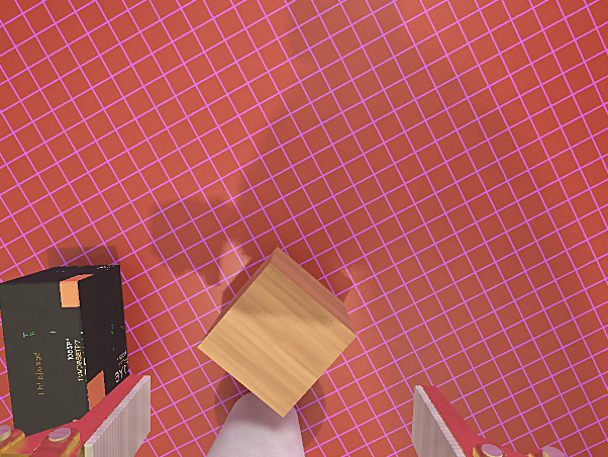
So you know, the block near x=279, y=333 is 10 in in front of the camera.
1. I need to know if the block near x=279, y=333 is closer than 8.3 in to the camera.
no
